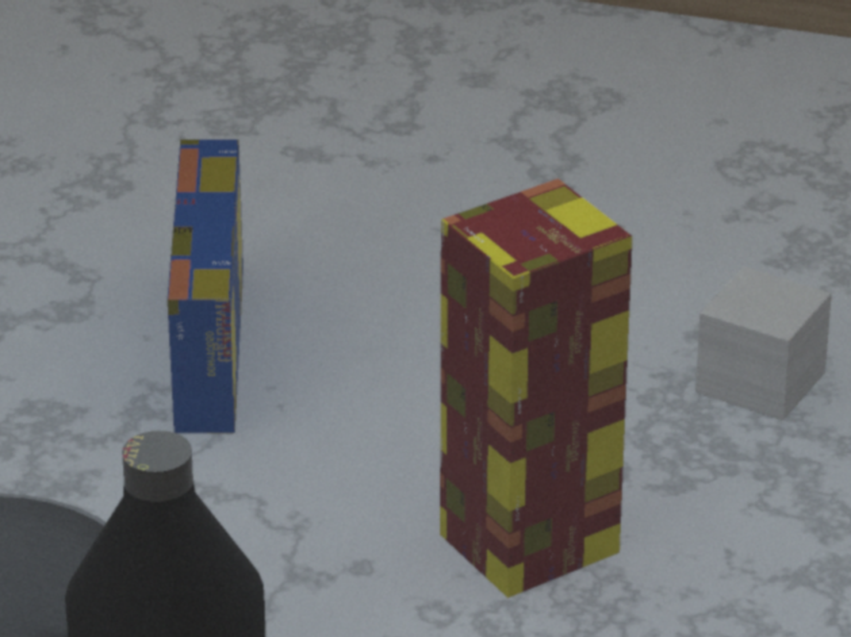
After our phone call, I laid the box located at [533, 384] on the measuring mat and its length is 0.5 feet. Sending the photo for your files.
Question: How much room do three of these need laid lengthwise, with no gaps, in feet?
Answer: It works out to 1.5 feet.

